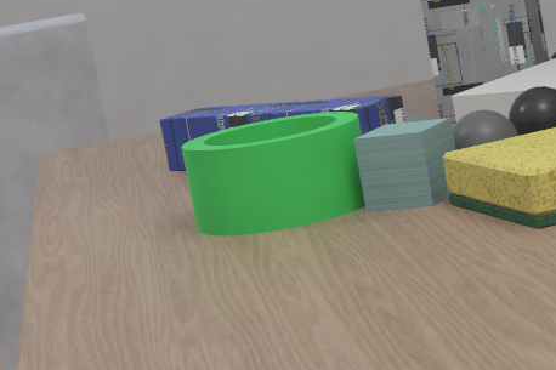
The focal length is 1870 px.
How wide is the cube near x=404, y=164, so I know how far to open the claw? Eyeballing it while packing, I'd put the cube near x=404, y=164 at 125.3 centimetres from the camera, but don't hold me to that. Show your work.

Distance from the camera: about 101.2 cm
Endpoints: (359, 170), (442, 161)
Size in pixels = sqrt((442 - 359)^2 + (170 - 161)^2) = 83 px
Actual size = distance from the camera * size in pixels / focal length = 101.2 * 83 / 1870 = 4.5 cm
